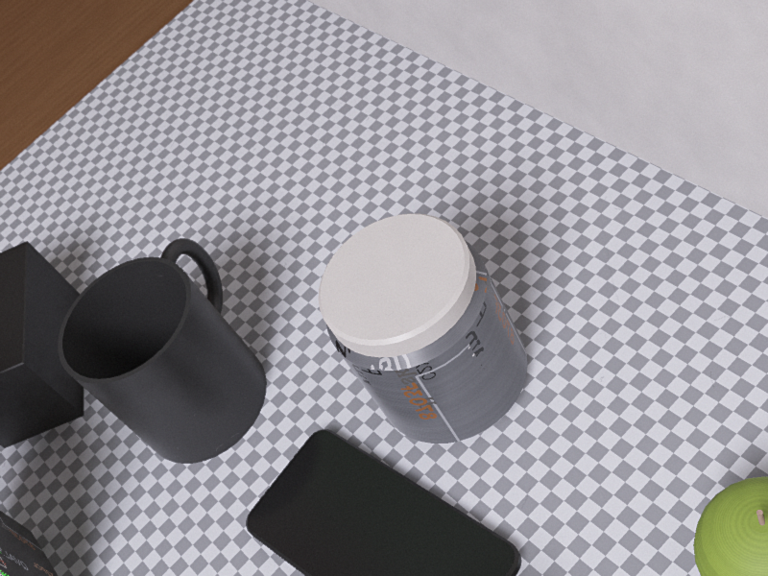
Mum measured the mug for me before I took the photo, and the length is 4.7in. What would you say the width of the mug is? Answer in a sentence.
The physical width of the mug comes out to 3.3in.

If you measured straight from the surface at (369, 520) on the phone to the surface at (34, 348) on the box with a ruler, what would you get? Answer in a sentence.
A straight line from the surface at (369, 520) on the phone to the surface at (34, 348) on the box would be 9.3in long.

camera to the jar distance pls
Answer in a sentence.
Along the camera's viewing axis, the jar is 19.8in out.

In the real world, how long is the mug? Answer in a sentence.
The true length of the mug, not its pixel size, is 4.7in.

